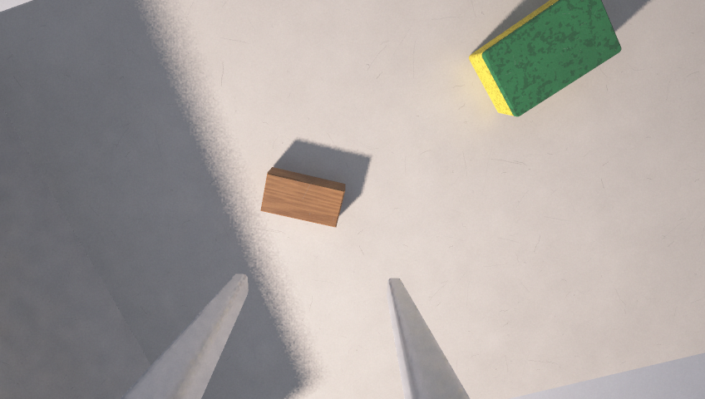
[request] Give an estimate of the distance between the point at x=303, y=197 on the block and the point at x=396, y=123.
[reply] That's roughly 10.9 cm.
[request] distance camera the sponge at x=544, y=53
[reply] The sponge at x=544, y=53 sits about 28.3 cm away.
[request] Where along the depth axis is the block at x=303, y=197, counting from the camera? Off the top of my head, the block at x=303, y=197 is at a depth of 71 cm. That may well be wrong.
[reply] The depth is 33.2 cm.
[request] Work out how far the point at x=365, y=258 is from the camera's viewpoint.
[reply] About 37.8 cm.
